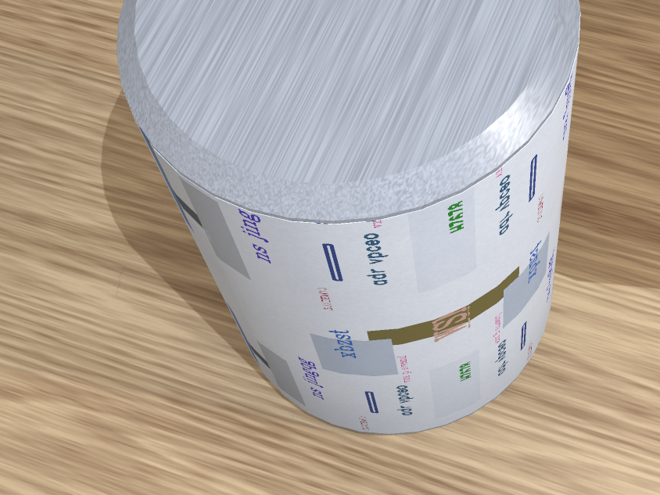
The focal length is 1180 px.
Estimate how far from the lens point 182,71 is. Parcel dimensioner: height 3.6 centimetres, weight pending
Around 18.2 centimetres
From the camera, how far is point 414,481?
Around 26.1 centimetres
